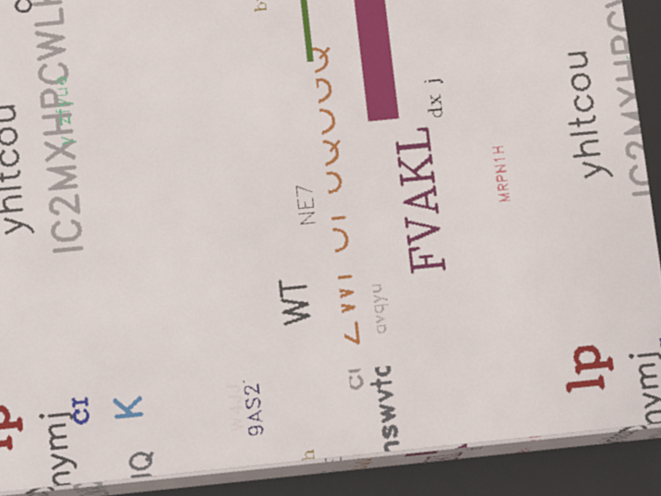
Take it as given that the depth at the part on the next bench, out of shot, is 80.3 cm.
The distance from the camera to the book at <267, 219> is 59.5 cm.
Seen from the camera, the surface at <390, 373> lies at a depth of 58.8 cm.
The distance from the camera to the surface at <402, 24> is 60.9 cm.
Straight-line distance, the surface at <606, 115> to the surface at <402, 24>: 6.3 cm.
